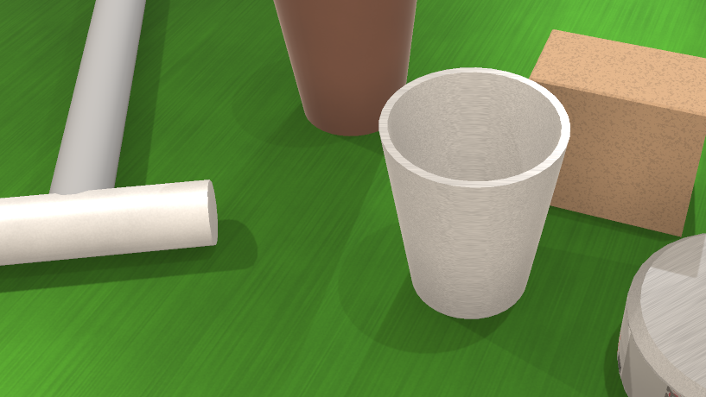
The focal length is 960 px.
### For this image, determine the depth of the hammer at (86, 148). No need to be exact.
42 cm.

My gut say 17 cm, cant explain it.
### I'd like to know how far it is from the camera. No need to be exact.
42 cm.

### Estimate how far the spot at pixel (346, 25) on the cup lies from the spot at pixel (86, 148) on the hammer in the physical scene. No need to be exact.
12 cm.

